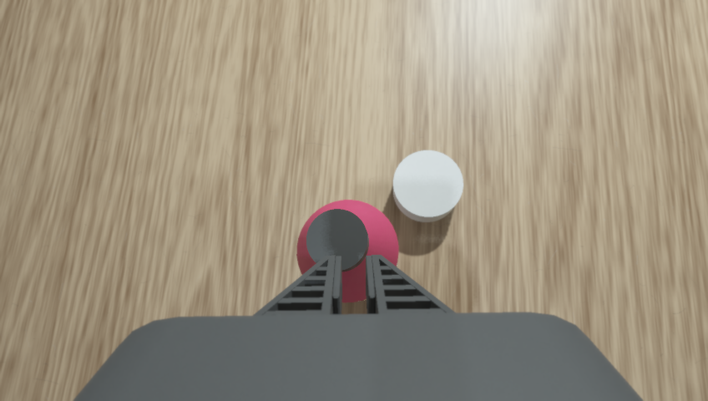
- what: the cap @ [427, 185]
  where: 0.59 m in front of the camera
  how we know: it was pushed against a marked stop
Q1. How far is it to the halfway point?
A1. 0.295 m

